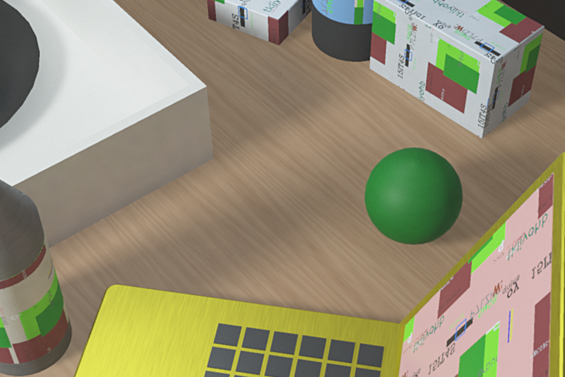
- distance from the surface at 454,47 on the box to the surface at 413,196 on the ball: 5.8 inches
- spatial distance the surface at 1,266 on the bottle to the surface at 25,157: 9.1 inches
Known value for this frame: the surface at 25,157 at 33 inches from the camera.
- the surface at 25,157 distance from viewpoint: 33 inches
